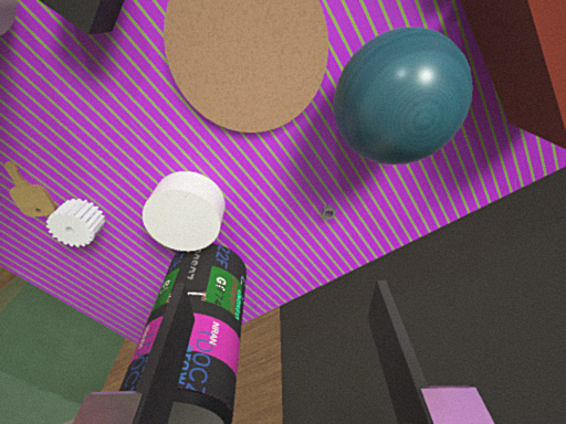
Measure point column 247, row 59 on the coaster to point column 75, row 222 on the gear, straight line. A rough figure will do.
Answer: ~6 in
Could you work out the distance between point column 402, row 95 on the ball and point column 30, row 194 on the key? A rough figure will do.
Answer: ~10 in
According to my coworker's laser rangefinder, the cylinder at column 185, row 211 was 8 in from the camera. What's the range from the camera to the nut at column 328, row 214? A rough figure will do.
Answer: ~9 in
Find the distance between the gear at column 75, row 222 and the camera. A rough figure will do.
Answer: ~8 in
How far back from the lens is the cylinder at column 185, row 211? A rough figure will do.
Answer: 8 in
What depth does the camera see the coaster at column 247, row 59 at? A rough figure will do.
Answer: ~7 in
